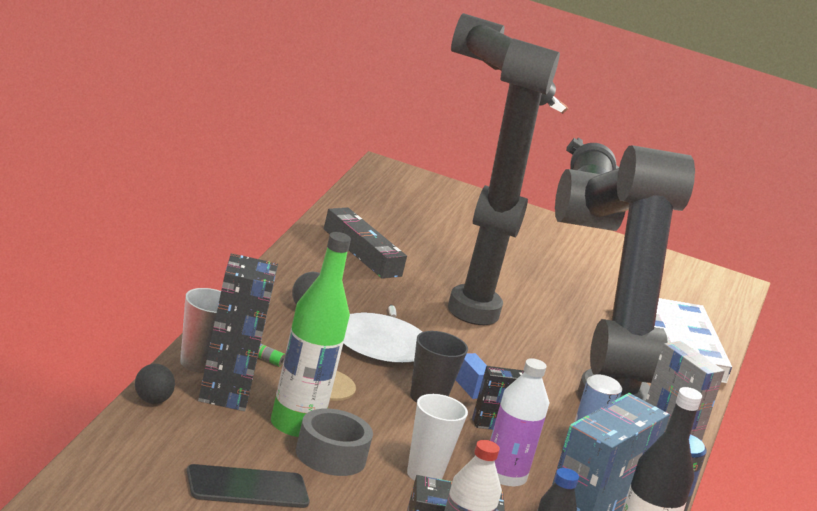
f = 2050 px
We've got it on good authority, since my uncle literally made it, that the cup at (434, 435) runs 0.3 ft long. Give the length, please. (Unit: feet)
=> 0.3
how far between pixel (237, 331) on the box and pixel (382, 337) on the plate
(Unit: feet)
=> 1
